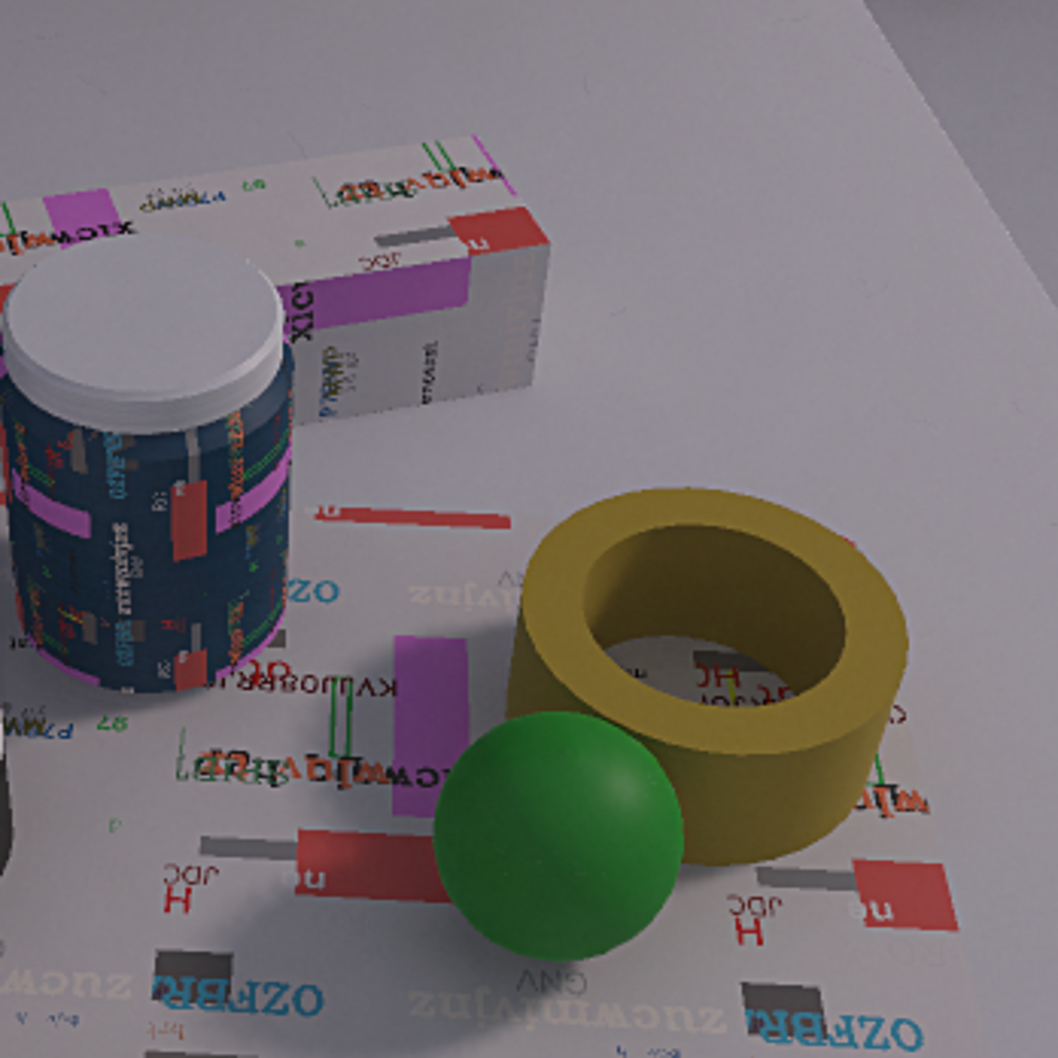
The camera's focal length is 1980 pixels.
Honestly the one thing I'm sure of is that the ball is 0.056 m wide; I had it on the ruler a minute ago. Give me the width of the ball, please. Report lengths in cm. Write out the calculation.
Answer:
Real size ≈ 5.6 cm (given)
So the width is 5.6 cm.
